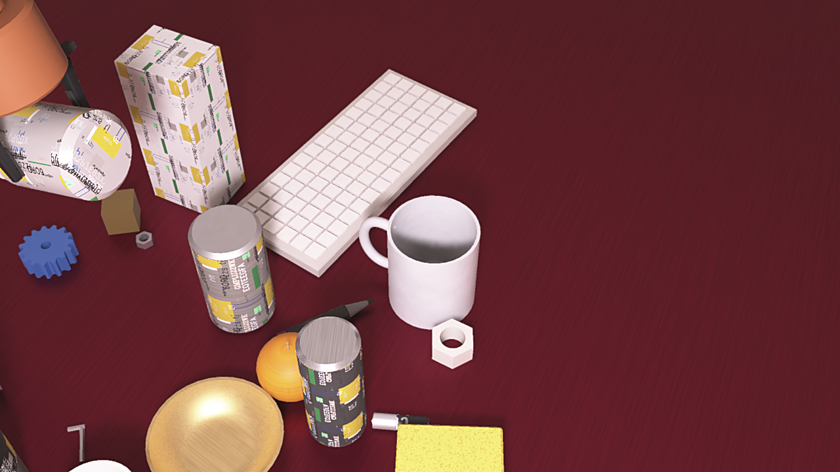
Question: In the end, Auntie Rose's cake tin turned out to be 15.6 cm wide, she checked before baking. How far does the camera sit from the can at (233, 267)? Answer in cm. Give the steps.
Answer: Real span ≈ 6.4 cm
Opposite edges: (199, 277), (267, 260)
Span in the image = √((267 - 199)² + (277 - 260)²) = 70 px
Focal length ≈ 920 px
Distance = focal length · real span / span in the image = 920 · 6.4 / 70 = 84.1 cm
